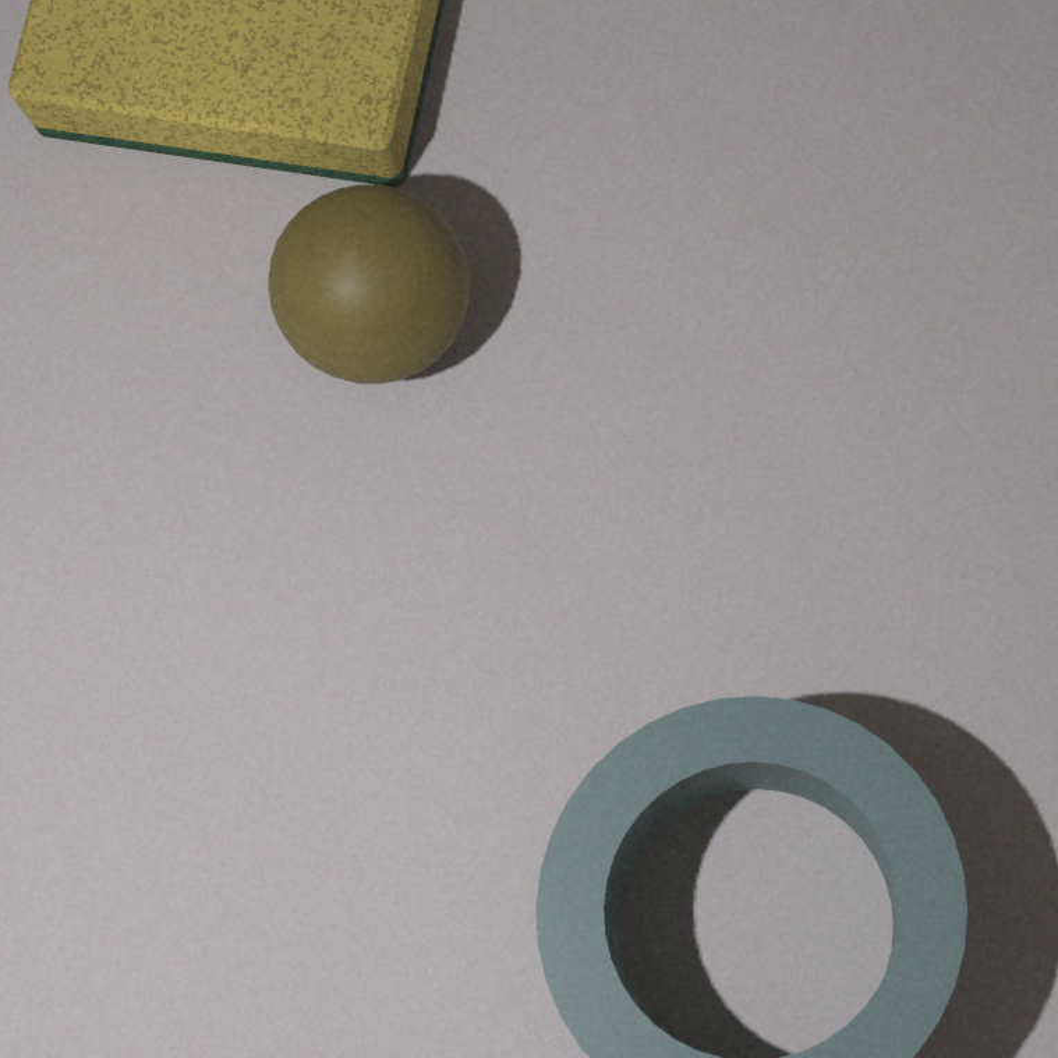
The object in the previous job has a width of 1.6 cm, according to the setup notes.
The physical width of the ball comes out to 5.5 cm.
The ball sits 64.5 cm from the camera.
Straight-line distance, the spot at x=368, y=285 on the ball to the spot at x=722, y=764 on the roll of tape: 16.4 cm.
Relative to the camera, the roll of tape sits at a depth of 61.6 cm.
